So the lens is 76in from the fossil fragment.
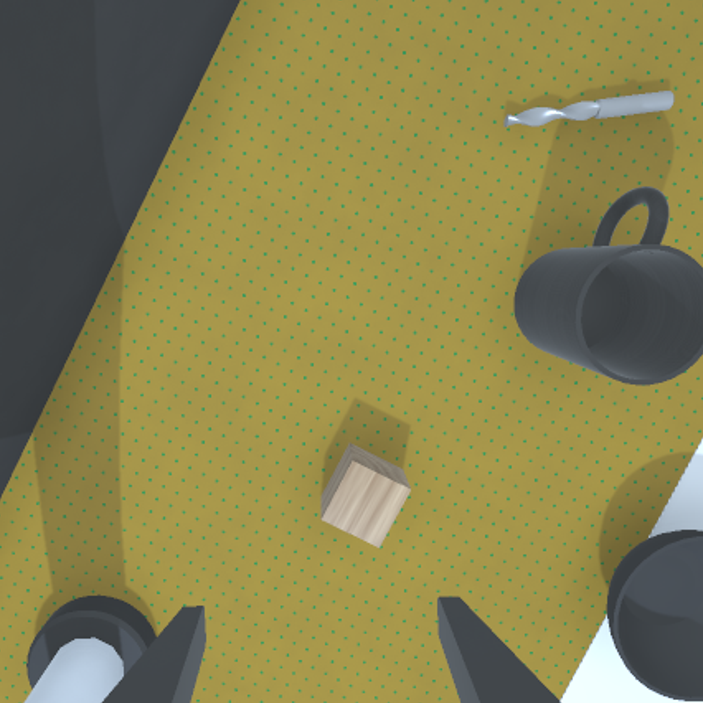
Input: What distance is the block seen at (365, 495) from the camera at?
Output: 14.8in.
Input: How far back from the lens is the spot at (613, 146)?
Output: 15.2in.
